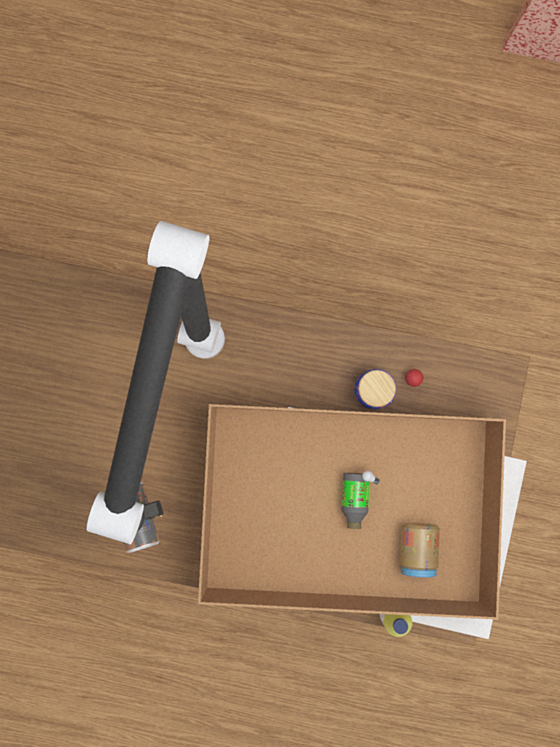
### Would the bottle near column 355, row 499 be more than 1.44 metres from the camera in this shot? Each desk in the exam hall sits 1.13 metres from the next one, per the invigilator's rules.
yep

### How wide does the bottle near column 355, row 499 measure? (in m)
about 0.06 metres

